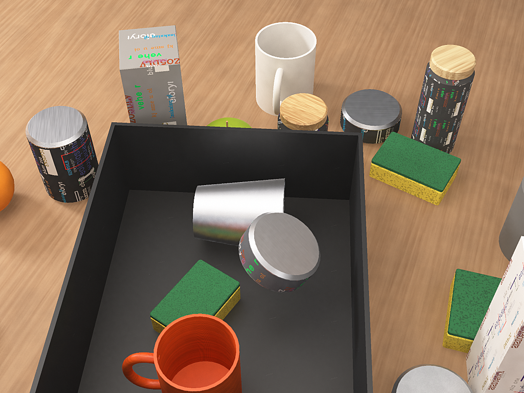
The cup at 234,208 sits 79.2 cm from the camera.
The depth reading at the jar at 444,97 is 86.7 cm.
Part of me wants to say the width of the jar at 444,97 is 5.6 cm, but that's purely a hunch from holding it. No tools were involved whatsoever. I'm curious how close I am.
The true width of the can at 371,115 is 8.3 cm.
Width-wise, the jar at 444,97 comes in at 5.8 cm.
